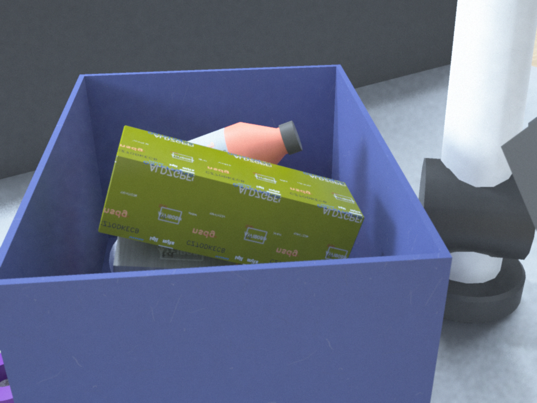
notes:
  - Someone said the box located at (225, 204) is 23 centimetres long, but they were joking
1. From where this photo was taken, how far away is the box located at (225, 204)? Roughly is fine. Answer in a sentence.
Its depth is about 53 centimetres.
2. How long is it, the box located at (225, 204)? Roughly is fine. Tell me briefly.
About 20 centimetres, I think.
